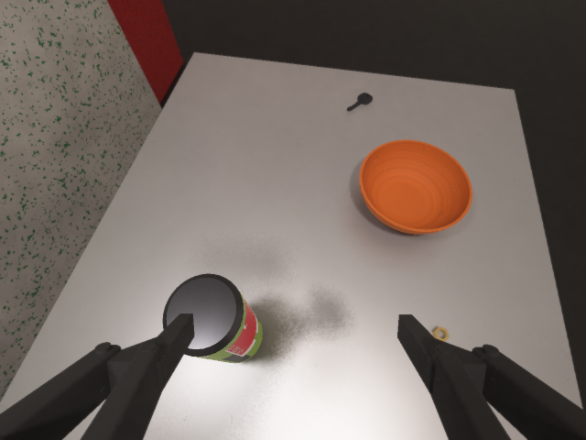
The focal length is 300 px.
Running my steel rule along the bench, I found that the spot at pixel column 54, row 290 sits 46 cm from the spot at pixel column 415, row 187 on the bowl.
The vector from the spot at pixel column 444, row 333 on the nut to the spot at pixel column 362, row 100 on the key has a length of 27.5 cm.
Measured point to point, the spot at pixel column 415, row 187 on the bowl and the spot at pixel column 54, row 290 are 46 cm apart.
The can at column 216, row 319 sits 15 cm from the camera.
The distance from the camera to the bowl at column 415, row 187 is 30.8 cm.
